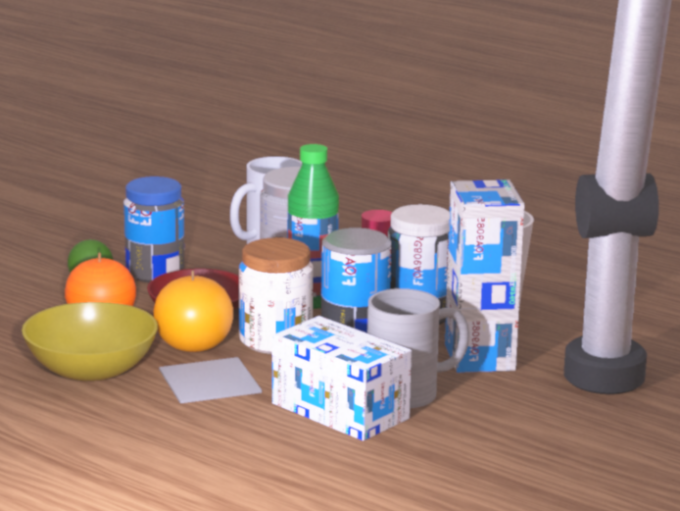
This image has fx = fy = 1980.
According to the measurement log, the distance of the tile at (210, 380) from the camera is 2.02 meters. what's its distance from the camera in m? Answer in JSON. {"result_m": 2.02}
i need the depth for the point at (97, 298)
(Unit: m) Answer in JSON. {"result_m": 2.11}
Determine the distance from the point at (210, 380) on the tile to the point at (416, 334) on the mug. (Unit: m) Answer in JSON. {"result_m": 0.23}
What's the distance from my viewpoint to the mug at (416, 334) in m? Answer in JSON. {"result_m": 1.94}
